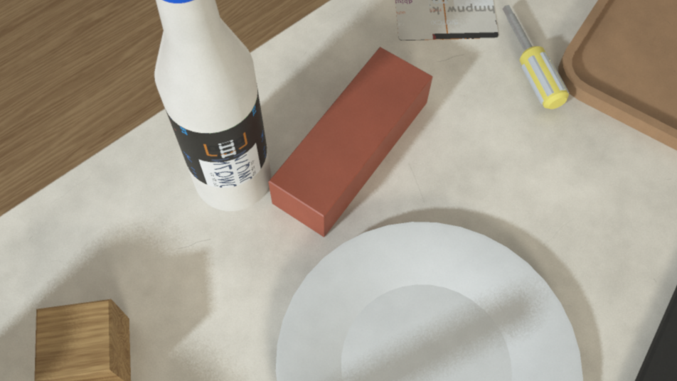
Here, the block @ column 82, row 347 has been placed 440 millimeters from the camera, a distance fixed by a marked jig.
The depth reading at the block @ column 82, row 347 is 440 millimeters.
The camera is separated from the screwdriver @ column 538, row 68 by 572 millimeters.
